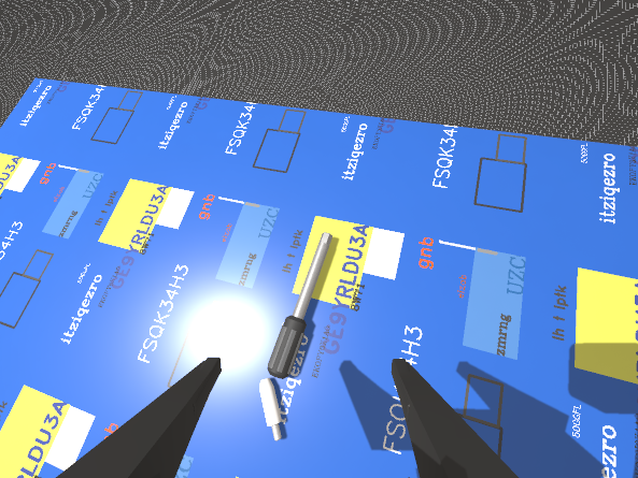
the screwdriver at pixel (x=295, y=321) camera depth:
23.8 cm.
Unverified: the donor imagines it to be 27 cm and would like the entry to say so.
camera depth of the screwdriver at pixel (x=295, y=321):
23.8 cm.
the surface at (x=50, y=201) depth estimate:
34.7 cm.
